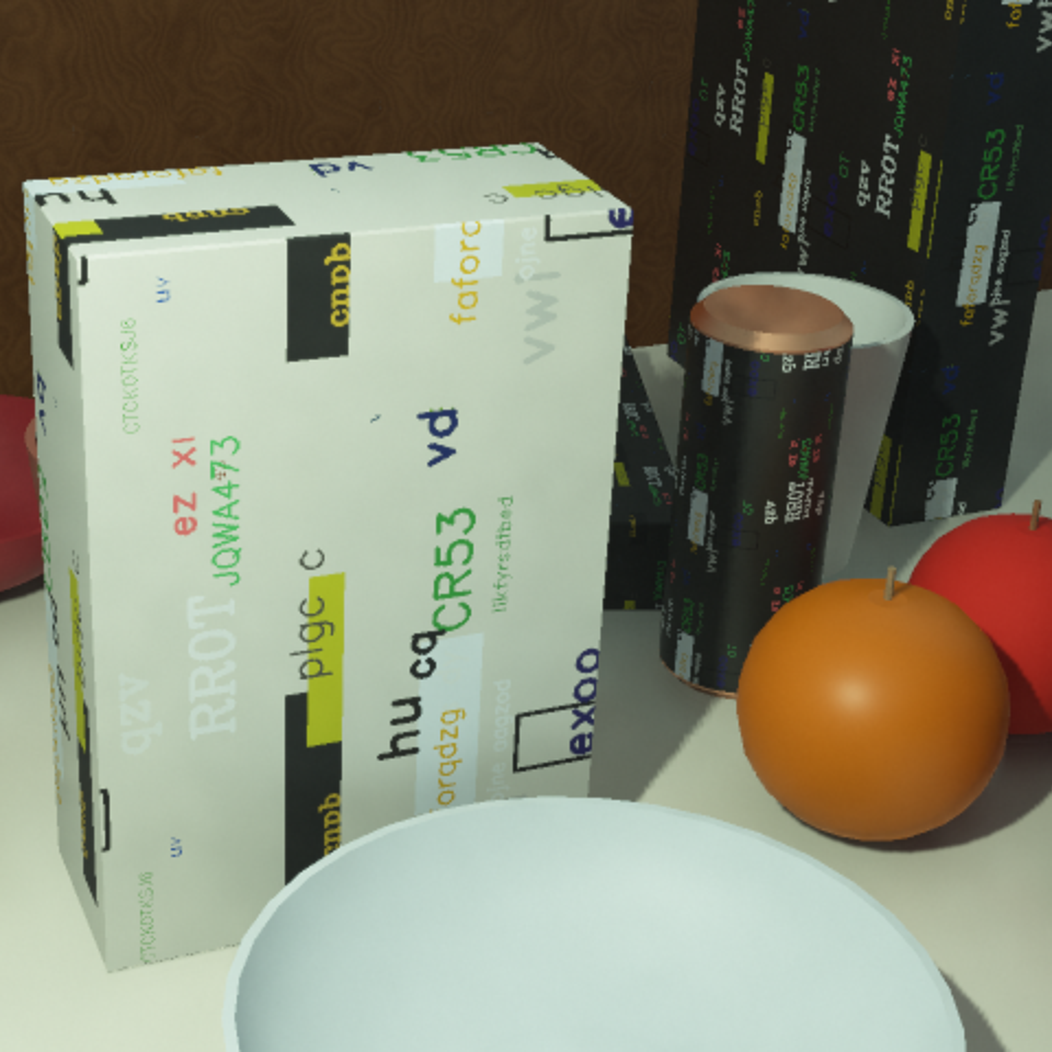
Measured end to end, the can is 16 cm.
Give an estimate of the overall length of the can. 16 cm.
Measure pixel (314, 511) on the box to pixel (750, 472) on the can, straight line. I get 21.9 cm.
